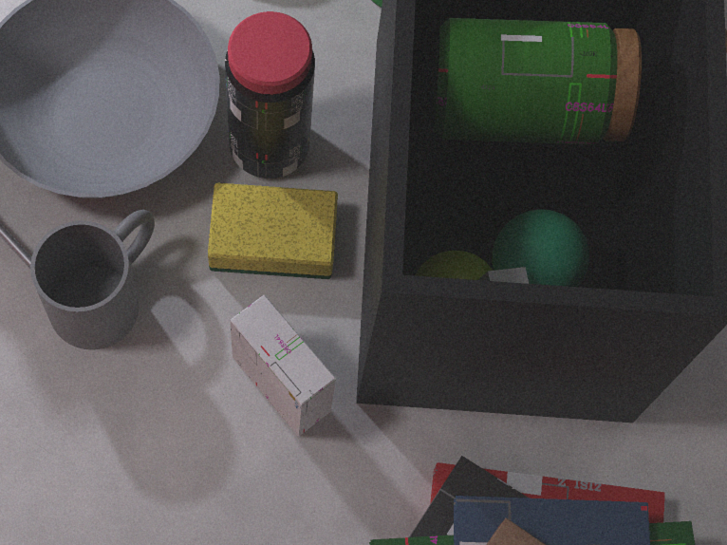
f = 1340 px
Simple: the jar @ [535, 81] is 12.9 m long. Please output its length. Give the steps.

12.9 m can't be right, so I'll go by the picture.
Depth: about 84.6 cm
Edges: (433, 77), (640, 85)
Span in the image = sqrt((640 - 433)^2 + (85 - 77)^2) = 207 px
Real span = depth * span in the image / focal length = 84.6 * 207 / 1340 = 13.1 cm
